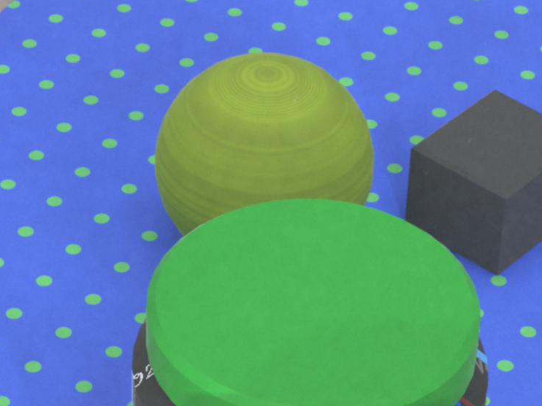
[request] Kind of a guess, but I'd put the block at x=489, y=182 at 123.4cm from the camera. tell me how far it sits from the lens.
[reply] 78.7cm
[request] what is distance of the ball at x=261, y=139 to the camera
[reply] 75.8cm
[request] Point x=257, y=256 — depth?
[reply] 60cm
